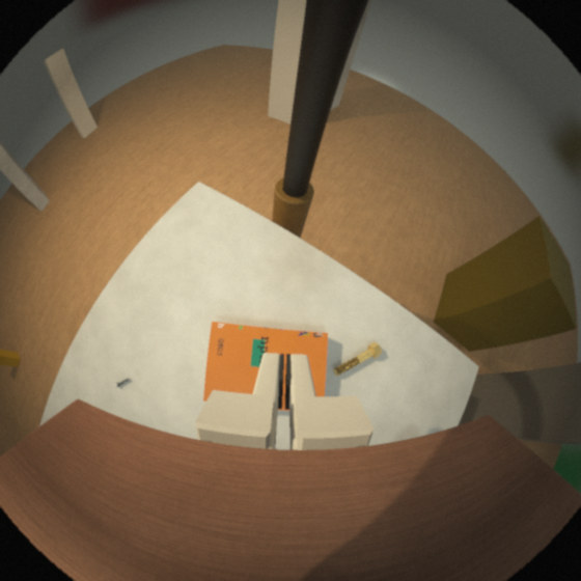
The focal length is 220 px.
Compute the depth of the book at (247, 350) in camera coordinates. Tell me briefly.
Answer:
Seen from the camera, the book at (247, 350) lies at a depth of 13.4 in.
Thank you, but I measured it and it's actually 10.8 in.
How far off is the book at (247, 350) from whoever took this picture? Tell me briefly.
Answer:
The distance from the camera to the book at (247, 350) is 10.8 in.
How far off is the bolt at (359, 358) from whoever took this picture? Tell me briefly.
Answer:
The depth of the bolt at (359, 358) is 11.8 in.
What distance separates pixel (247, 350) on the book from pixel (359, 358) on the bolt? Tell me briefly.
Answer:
The distance from pixel (247, 350) on the book to pixel (359, 358) on the bolt is 6.1 in.
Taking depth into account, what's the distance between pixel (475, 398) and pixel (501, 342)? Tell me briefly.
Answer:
Straight-line distance, pixel (475, 398) to pixel (501, 342): 12.7 in.
